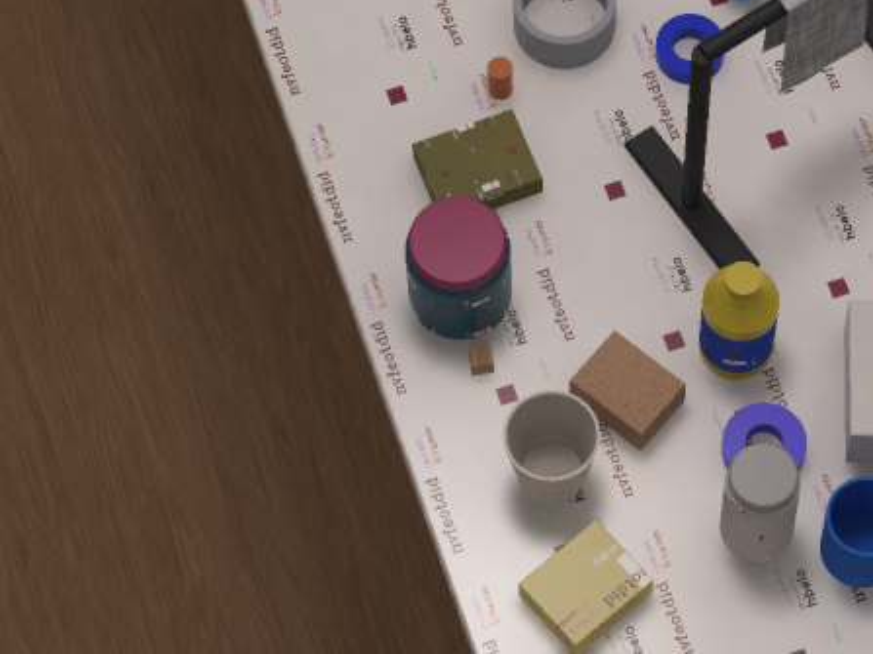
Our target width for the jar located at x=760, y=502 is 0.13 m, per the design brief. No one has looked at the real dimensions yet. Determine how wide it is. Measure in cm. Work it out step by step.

Distance from the camera ≈ 292.6 cm
Endpoints: (722, 497), (796, 506)
Apparent size = √((796 − 722)² + (506 − 497)²) = 75 px
Focal length ≈ 3640 px
Physical size = distance from the camera × apparent size / focal length = 292.6 × 75 / 3640 = 6.0 cm
